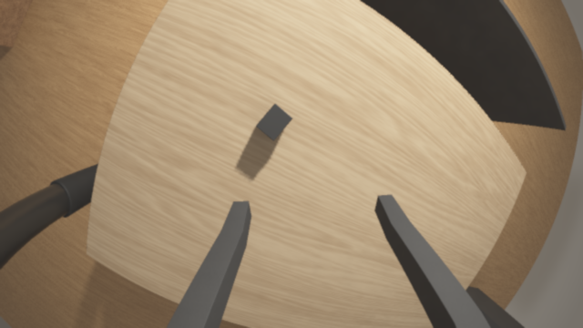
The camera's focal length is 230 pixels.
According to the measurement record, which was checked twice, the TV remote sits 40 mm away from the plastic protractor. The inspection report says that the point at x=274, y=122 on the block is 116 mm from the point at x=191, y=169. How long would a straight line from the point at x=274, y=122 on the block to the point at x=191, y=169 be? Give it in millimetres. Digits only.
116
